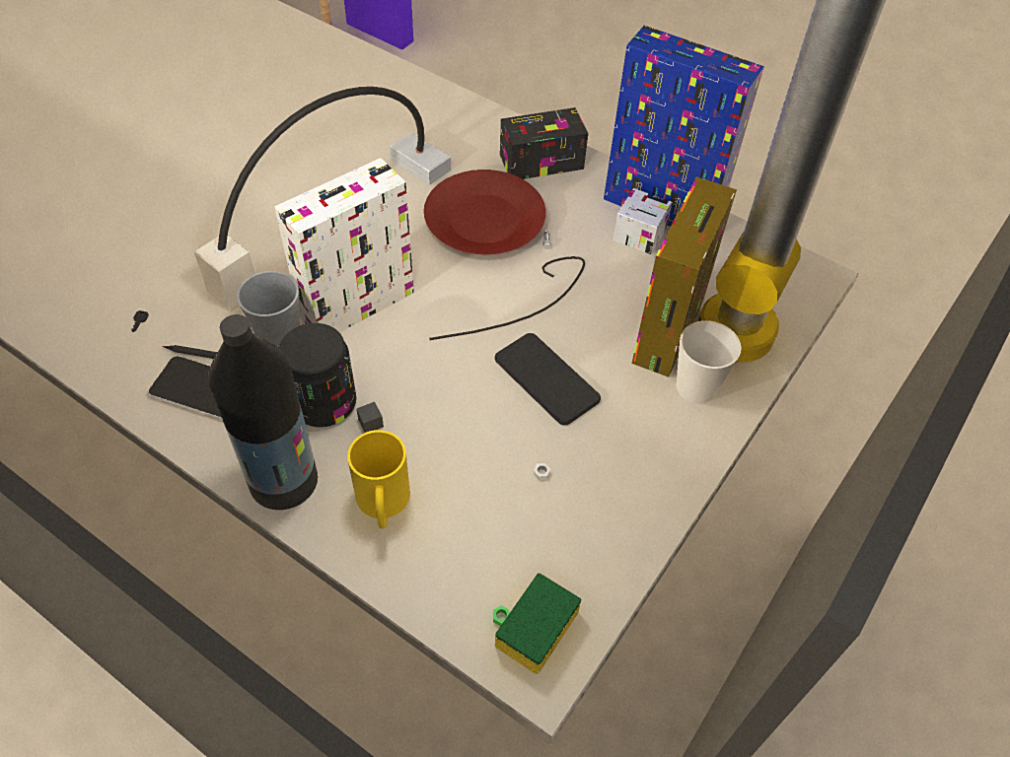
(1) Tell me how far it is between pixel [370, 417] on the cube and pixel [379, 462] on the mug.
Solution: 71 mm.
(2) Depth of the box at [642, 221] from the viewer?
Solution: 1426 mm.
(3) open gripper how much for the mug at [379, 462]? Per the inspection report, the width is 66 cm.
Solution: It looks closer to 66 mm, so I'd double-check that 66 cm.
